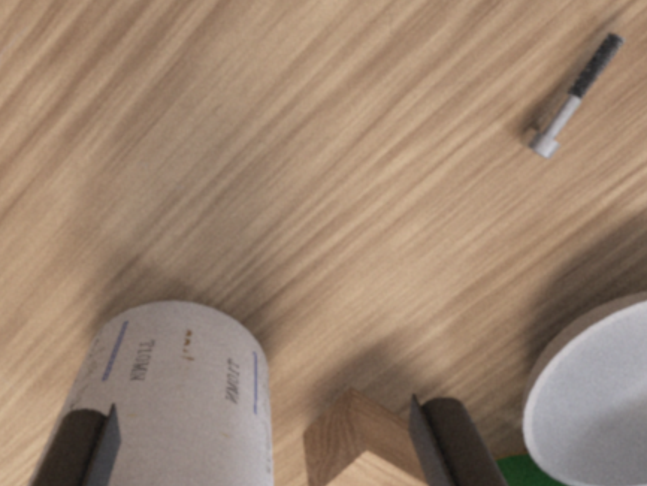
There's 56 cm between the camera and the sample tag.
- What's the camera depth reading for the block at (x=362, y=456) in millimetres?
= 197
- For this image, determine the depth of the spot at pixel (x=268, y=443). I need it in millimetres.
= 169
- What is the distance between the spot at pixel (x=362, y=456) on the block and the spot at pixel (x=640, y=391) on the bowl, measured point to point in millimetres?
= 128
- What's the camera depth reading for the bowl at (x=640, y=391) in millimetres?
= 240
